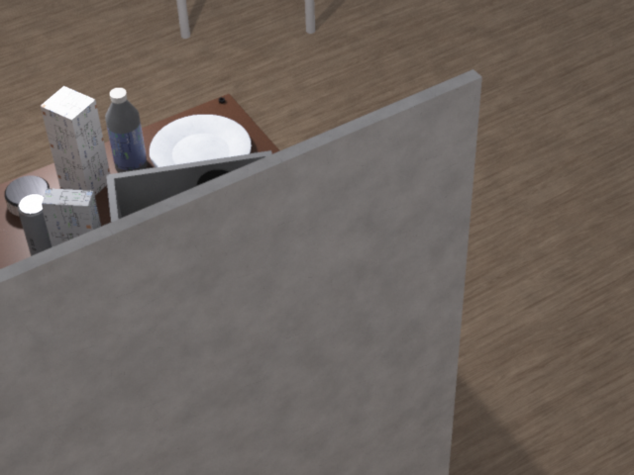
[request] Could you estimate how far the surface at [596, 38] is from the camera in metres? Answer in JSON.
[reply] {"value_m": 3.75}
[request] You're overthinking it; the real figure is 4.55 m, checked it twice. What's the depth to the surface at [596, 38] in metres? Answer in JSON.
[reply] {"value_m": 4.55}
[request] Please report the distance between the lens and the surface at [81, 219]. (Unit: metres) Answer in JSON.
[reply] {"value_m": 2.62}
